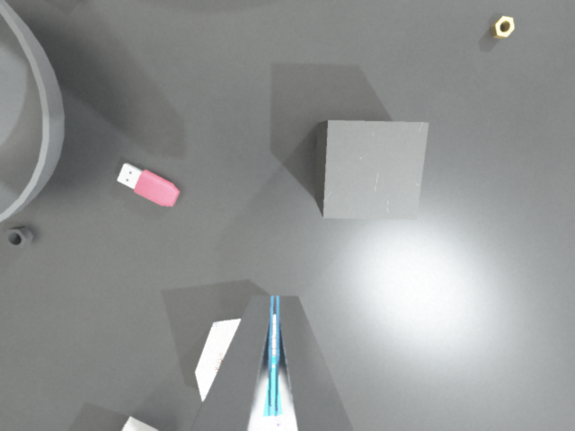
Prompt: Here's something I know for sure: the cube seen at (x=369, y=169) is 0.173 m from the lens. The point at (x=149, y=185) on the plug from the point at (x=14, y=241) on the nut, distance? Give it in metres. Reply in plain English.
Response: The Euclidean distance from the point at (x=149, y=185) on the plug to the point at (x=14, y=241) on the nut measures 0.11 m.

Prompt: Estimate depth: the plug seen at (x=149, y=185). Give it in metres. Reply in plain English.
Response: The scene depth at the plug seen at (x=149, y=185) is 0.217 m.

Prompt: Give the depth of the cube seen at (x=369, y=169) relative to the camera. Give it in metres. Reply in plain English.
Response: Along the camera's viewing axis, the cube seen at (x=369, y=169) is 0.173 m out.

